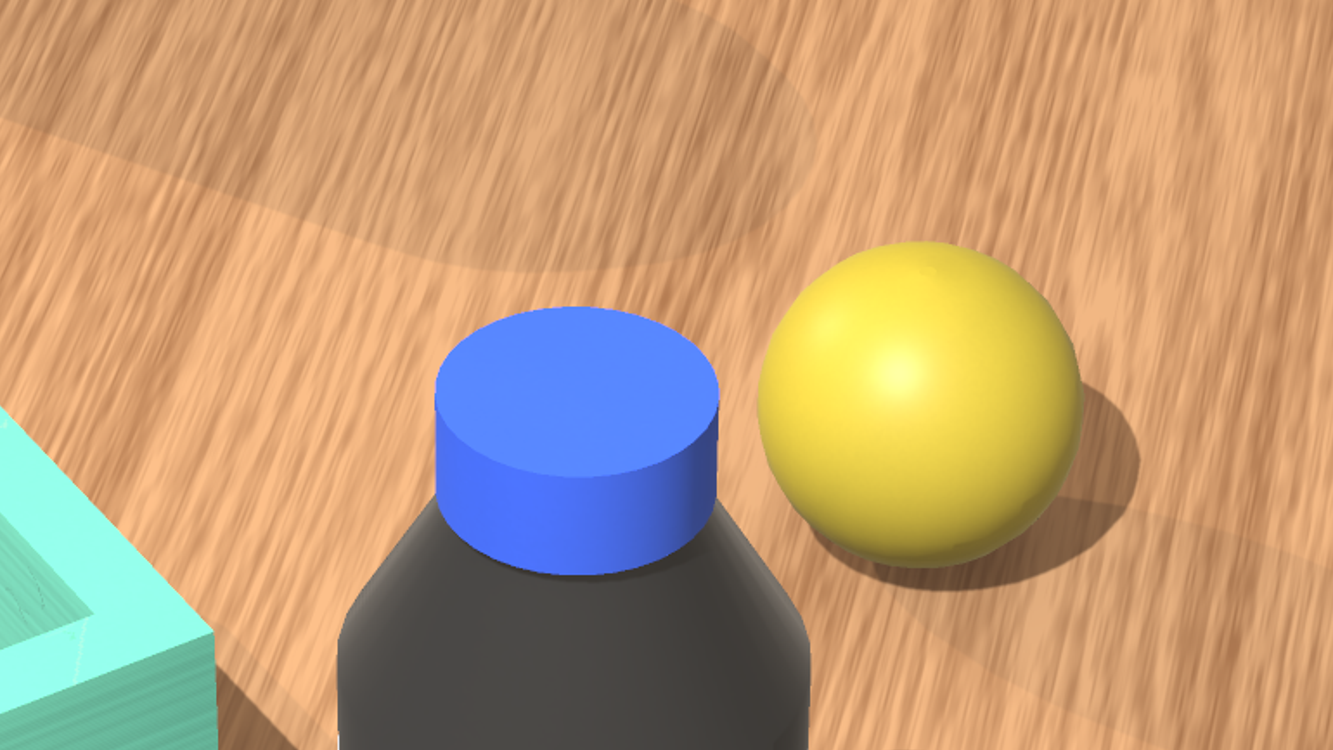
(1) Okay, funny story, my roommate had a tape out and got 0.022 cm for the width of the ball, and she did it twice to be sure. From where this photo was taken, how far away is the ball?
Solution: 79.9 cm.
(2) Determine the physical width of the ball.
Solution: It looks closer to 4.2 cm, so I'd double-check that 0.022 cm.
